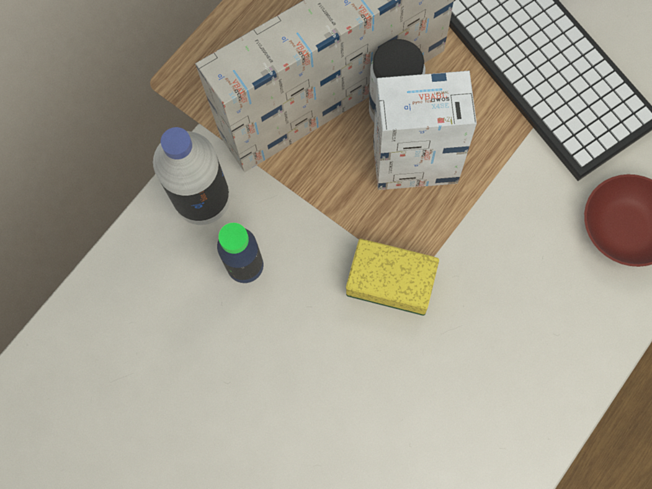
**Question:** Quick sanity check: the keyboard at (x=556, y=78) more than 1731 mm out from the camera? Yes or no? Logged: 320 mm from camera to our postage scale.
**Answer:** no

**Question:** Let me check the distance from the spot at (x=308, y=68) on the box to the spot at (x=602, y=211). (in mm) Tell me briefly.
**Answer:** The distance is about 386 mm.

